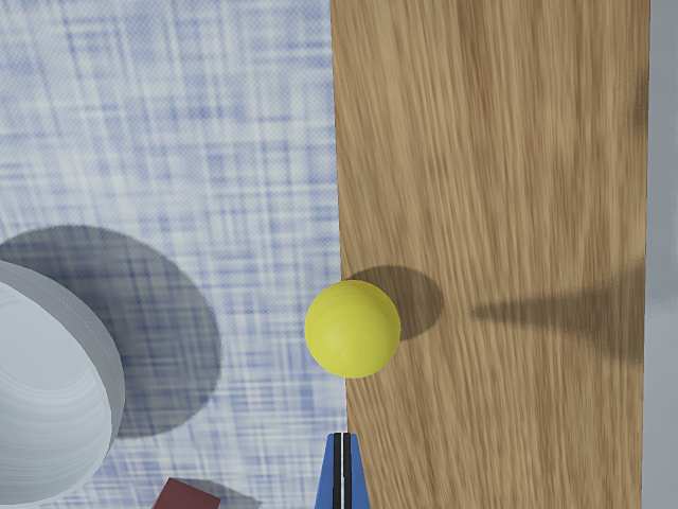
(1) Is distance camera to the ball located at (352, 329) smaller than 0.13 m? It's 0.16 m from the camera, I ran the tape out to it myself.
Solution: No.
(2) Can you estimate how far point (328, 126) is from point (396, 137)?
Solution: 0.03 m.
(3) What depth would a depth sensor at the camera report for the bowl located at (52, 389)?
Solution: 0.22 m.
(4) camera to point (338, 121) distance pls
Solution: 0.18 m.
